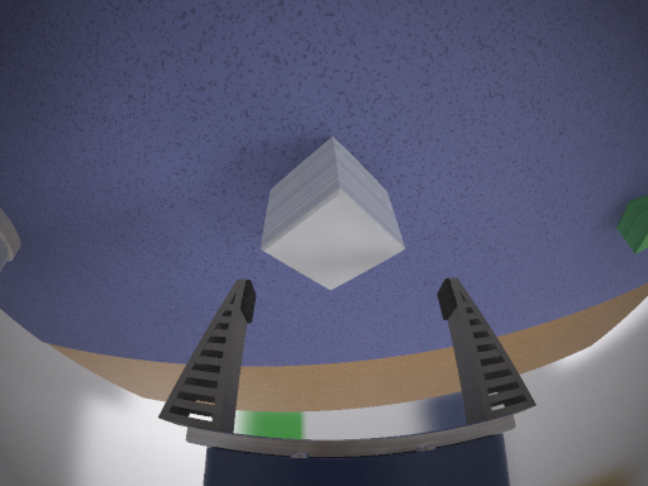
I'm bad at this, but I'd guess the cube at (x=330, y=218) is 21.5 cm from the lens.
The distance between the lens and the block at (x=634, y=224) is 16.2 cm.
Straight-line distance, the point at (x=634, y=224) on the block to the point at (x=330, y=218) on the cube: 32.2 cm.
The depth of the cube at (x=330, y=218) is 11.4 cm.
